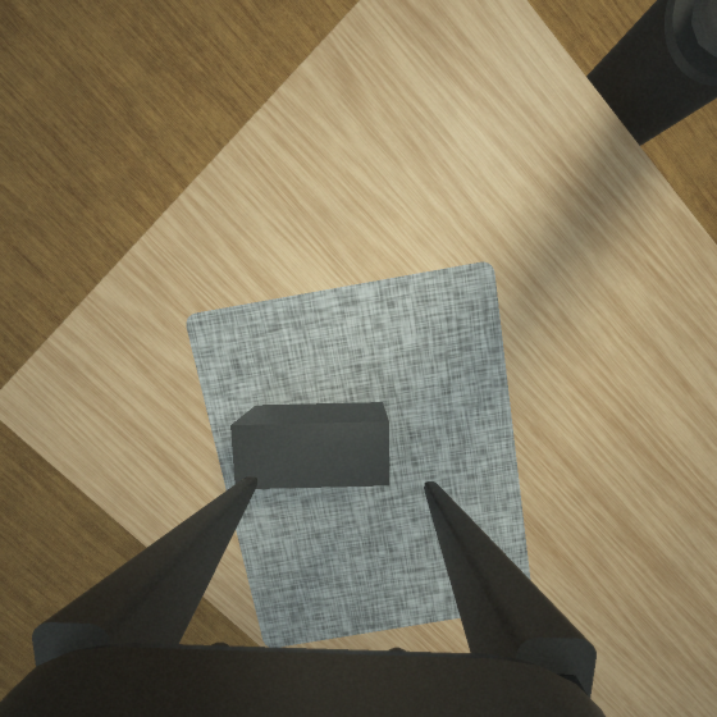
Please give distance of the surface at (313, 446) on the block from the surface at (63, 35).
1.462 m
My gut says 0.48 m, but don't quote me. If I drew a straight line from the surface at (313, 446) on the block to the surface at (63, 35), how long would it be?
1.462 m
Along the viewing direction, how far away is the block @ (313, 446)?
0.206 m
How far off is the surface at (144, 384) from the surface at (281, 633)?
0.271 m
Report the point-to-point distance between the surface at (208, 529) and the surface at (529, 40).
0.377 m
